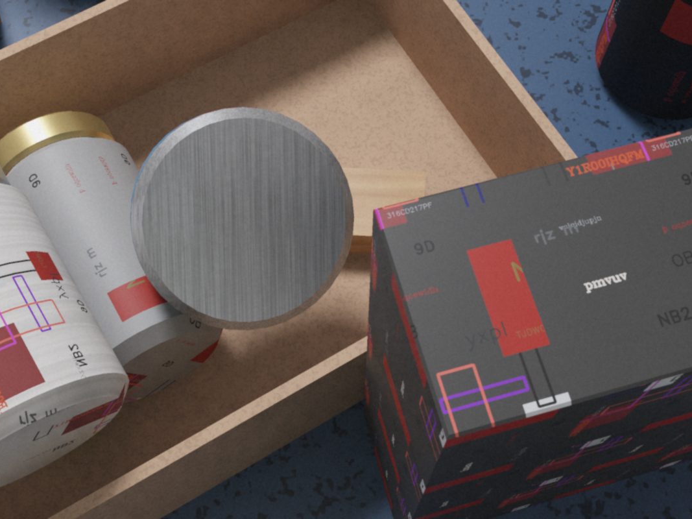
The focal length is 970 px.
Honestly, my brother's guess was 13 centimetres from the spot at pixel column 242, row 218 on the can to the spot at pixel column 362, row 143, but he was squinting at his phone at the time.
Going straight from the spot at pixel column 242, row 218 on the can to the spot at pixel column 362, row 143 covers 14.1 centimetres.
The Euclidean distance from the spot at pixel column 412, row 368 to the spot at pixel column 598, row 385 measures 4.6 centimetres.
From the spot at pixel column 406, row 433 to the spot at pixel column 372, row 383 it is 6.9 centimetres.
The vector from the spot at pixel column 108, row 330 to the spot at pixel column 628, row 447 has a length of 20.1 centimetres.
